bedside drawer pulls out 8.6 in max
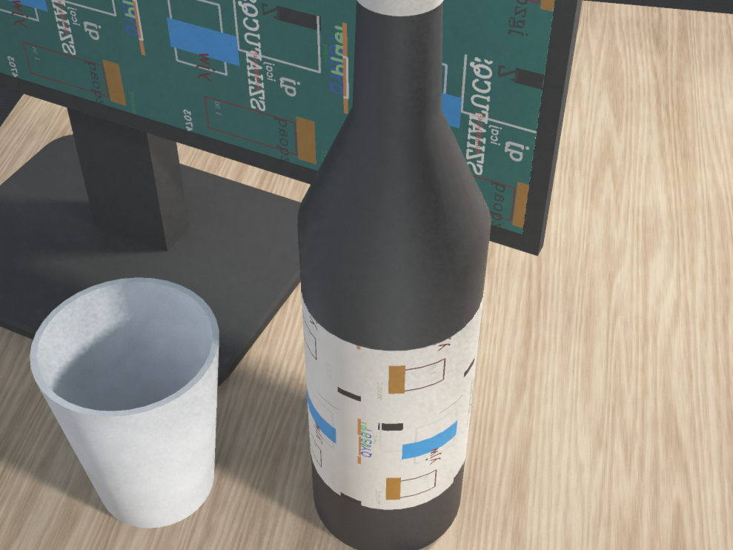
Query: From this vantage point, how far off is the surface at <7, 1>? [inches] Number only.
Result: 22.3
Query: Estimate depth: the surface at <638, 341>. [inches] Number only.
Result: 24.6
